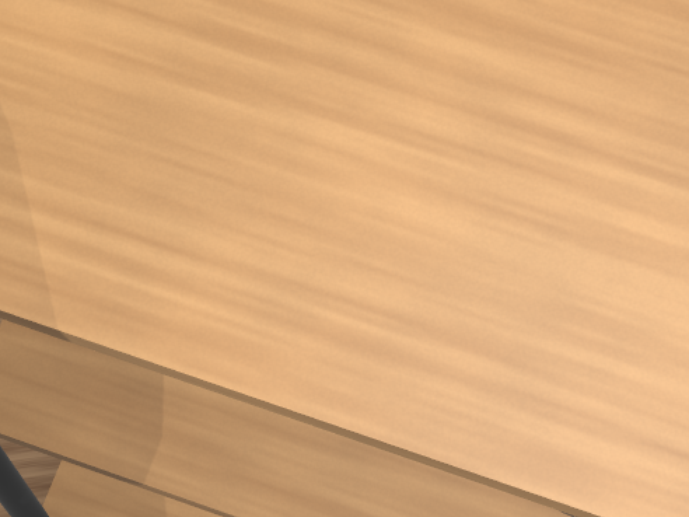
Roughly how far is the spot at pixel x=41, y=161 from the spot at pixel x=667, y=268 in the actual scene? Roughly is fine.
I get 14 centimetres.
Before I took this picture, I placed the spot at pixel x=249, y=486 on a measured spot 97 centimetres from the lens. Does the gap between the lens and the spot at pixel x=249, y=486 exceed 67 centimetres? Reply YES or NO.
YES
